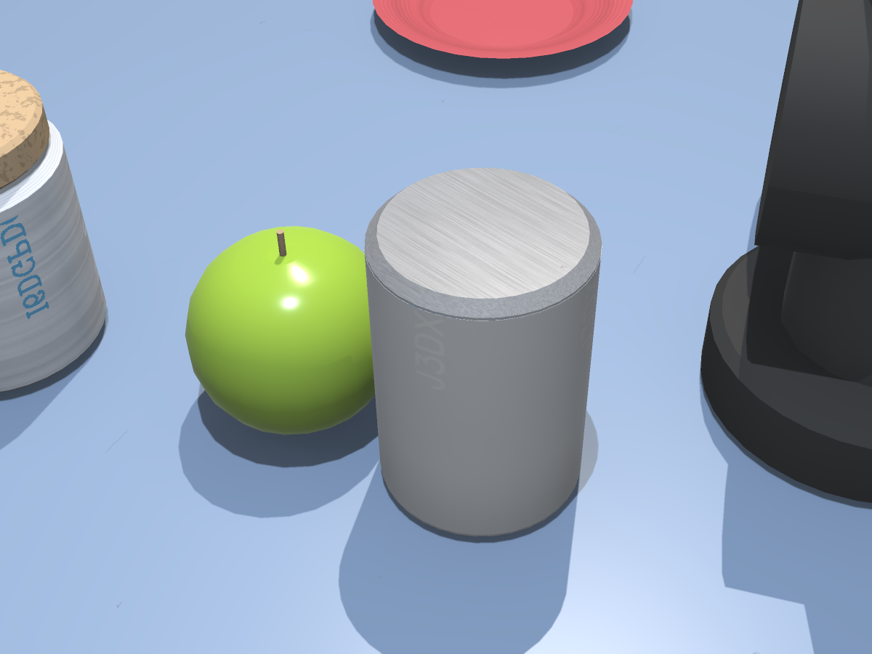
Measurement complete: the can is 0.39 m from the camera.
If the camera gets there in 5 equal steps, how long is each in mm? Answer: 78 mm
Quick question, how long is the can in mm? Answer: about 139 mm
